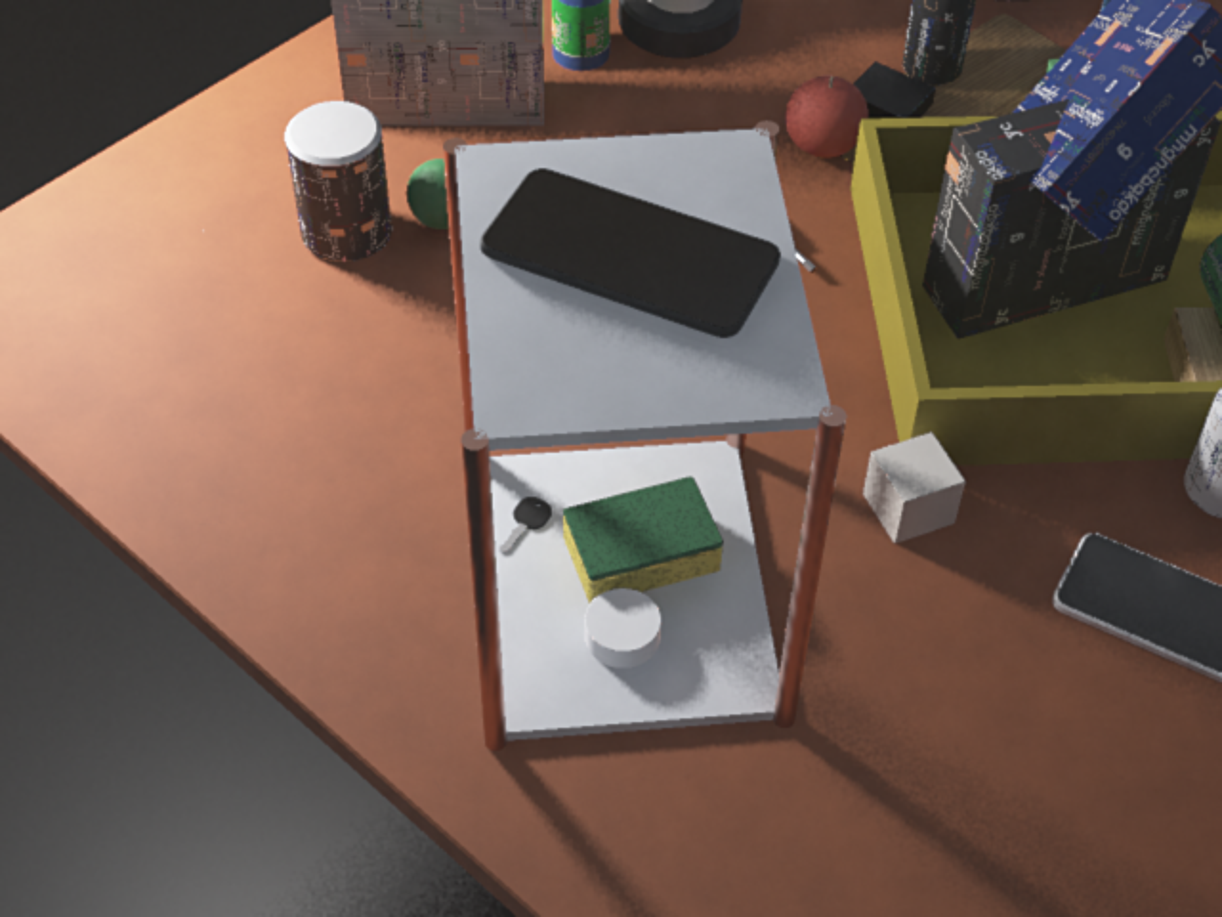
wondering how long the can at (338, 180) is about 126 millimetres
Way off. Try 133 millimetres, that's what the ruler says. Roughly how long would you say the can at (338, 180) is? 133 millimetres
